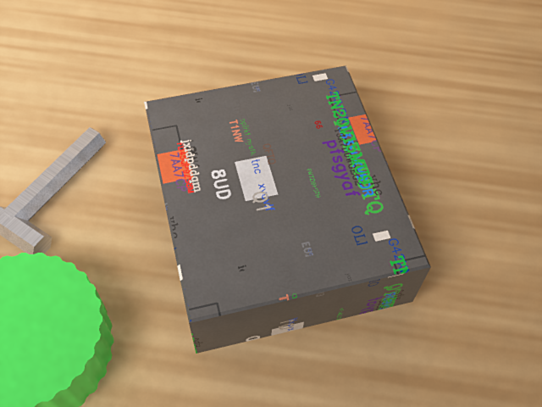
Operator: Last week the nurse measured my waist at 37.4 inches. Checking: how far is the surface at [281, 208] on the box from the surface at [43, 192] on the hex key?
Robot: 3.5 inches
